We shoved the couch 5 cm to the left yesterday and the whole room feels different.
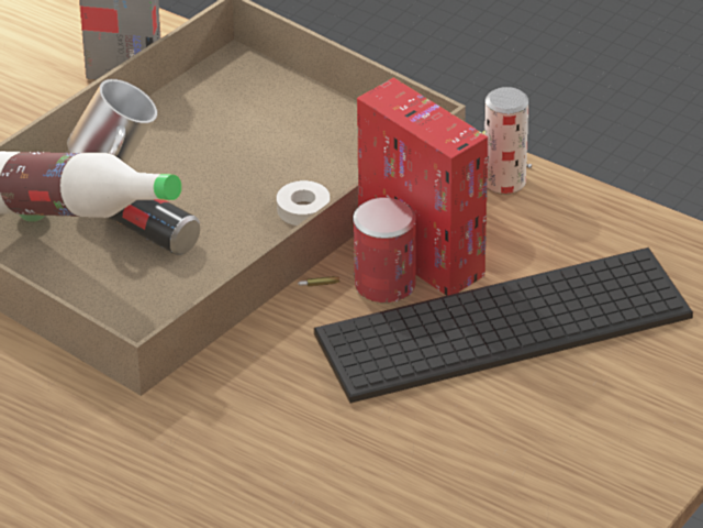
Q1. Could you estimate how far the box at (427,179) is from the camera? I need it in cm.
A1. 338 cm.

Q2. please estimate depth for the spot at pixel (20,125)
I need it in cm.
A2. 374 cm.

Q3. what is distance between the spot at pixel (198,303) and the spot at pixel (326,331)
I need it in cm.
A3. 16 cm.

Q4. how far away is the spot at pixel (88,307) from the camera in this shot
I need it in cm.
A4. 345 cm.

